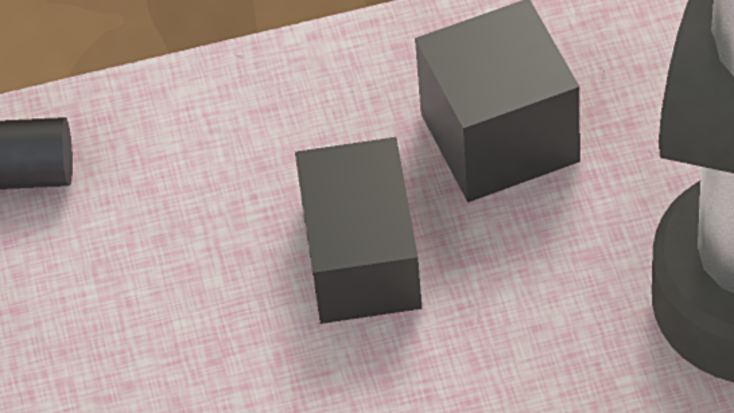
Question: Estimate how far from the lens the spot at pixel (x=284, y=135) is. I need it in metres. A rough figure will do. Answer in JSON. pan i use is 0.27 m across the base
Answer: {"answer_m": 1.17}

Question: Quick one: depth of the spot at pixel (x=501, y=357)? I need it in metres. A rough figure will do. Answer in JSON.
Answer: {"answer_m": 1.1}

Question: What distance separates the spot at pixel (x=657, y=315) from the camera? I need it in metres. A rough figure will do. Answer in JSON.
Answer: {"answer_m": 1.09}

